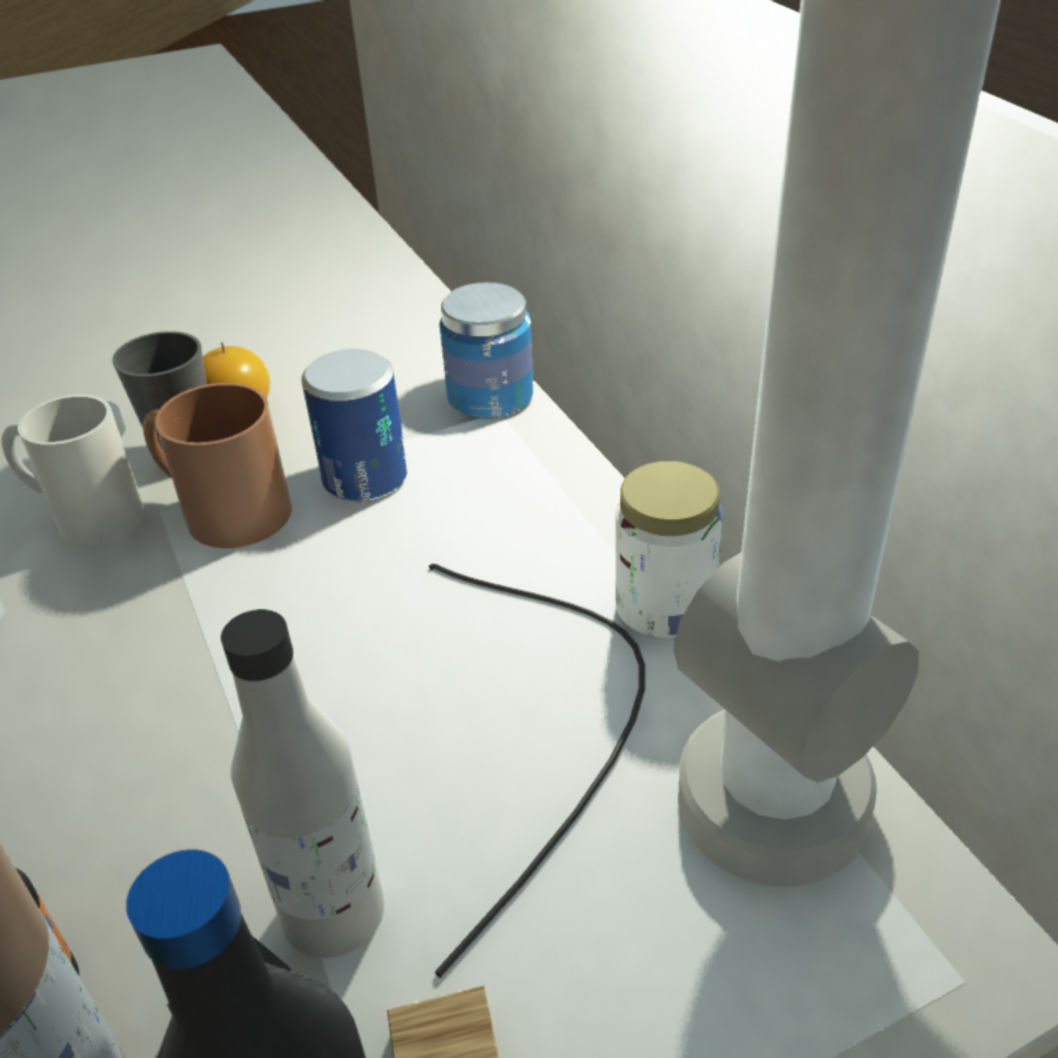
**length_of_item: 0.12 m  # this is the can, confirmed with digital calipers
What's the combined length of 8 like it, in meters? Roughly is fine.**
0.96 m.

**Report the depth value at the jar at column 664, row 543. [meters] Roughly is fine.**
Approximately 0.75 m.

